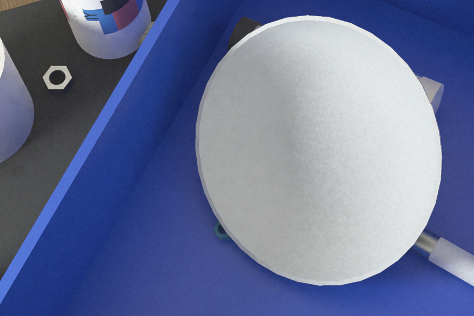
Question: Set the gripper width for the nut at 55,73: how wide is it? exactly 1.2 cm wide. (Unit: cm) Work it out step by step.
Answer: True span ~ 1.2 cm (given)
No estimate is needed, so the answer is 1.2 cm.
